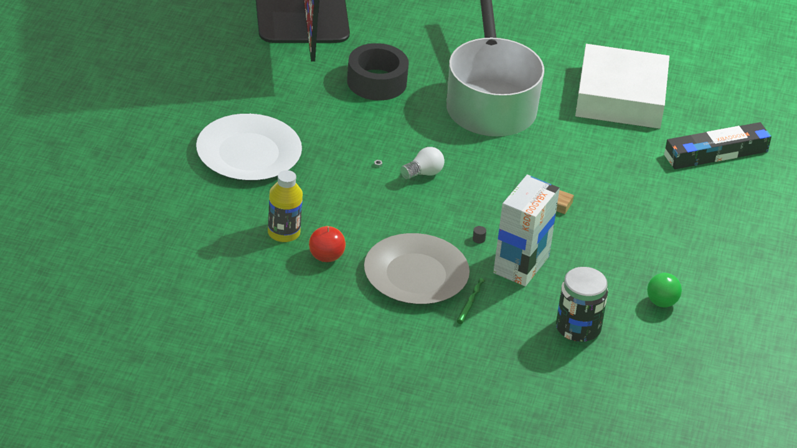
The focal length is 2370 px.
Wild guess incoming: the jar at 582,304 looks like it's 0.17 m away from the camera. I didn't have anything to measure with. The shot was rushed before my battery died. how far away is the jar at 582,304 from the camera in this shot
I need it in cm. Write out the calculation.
True size ≈ 12.2 cm
Edges: (576, 341), (588, 267)
Size in the image = √((588 − 576)² + (341 − 267)²) = 75 px
Distance = focal length × true size / size in the image = 2370 × 12.2 / 75 = 385.5 cm
